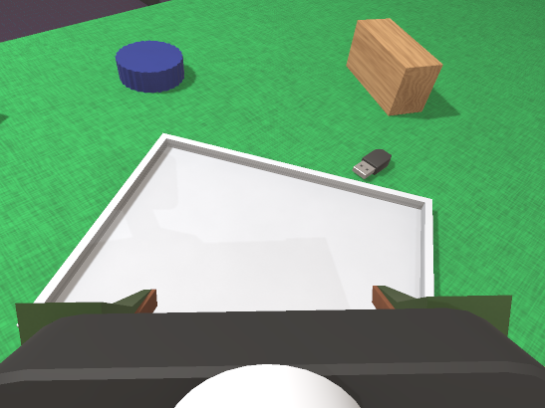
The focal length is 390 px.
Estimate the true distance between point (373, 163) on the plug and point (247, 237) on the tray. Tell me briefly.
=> They're about 11.7 cm apart.
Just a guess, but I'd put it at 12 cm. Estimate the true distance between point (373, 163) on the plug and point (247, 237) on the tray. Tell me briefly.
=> ~11.7 cm
